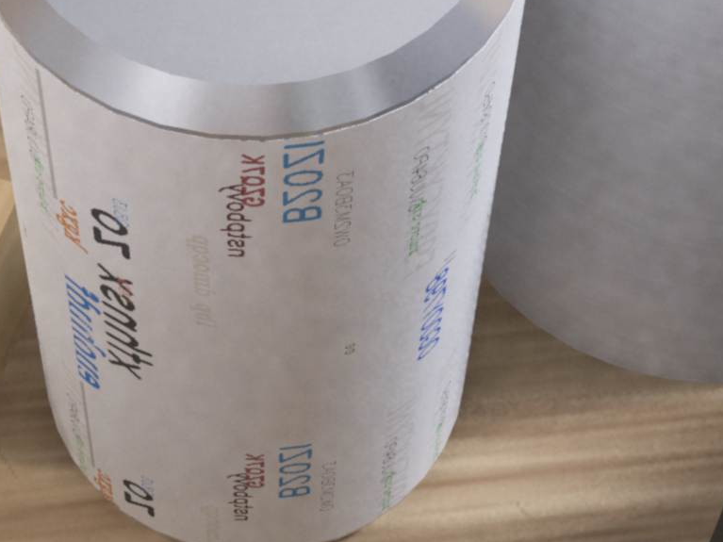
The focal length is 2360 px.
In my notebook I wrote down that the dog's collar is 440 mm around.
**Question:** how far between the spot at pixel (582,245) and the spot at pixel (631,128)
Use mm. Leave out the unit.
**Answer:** 34

